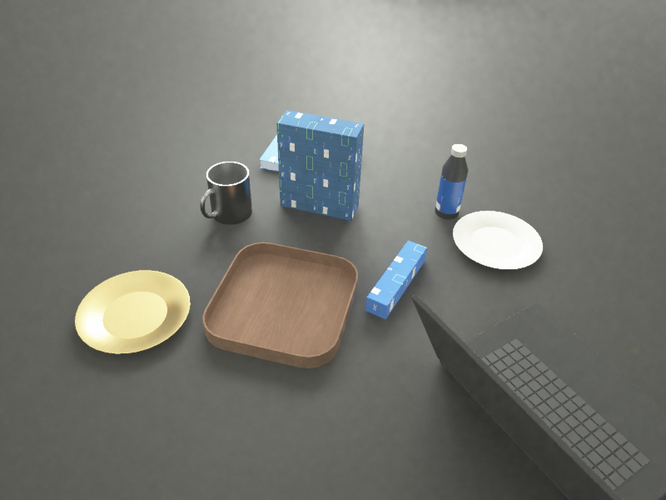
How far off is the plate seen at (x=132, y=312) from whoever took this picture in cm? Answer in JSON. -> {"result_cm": 103.2}
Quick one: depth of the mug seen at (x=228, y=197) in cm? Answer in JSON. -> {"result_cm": 117.6}
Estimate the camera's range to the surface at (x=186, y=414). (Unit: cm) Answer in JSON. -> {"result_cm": 88.7}
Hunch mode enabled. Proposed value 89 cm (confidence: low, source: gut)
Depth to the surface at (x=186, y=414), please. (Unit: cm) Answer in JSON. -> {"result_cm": 88.7}
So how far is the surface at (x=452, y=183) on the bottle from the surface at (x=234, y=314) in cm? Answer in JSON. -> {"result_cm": 51.6}
